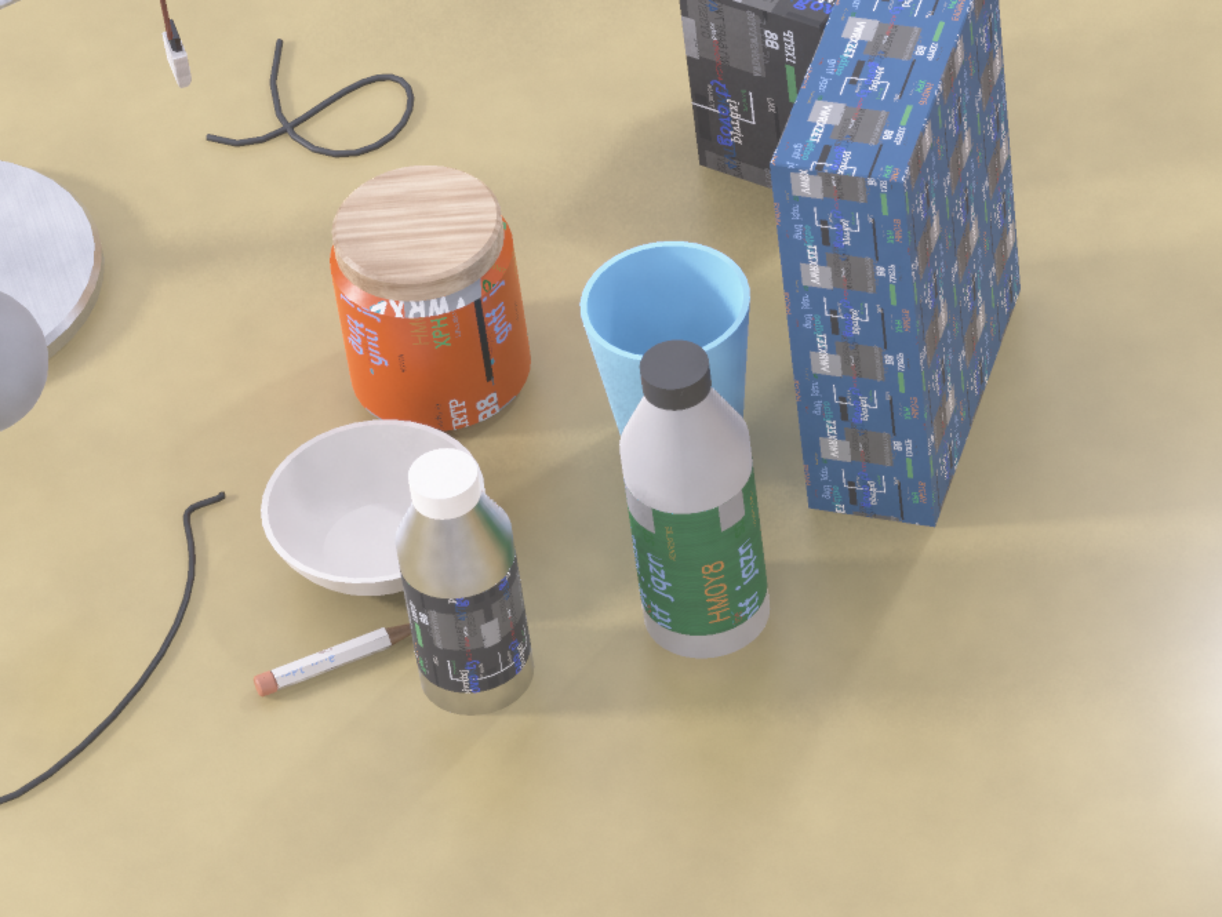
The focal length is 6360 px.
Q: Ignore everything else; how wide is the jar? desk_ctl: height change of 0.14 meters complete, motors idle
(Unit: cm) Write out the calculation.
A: Depth ≈ 289.9 cm
Endpoints: (339, 313), (519, 283)
Apparent size = √((519 − 339)² + (313 − 283)²) = 182 px
Physical size = depth × apparent size ÷ focal length = 289.9 × 182 ÷ 6360 = 8.3 cm
